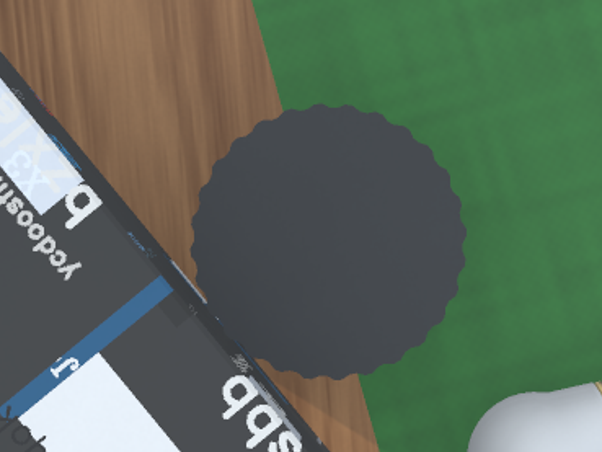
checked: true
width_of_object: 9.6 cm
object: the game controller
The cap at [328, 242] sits 38.9 cm from the camera.
